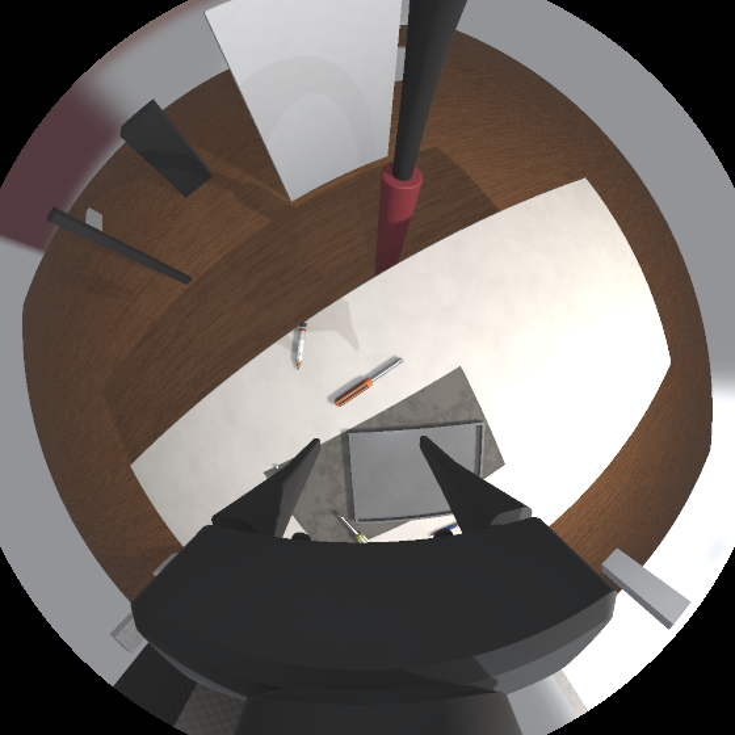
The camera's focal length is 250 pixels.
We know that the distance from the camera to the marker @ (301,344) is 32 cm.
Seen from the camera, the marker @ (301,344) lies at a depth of 32 cm.
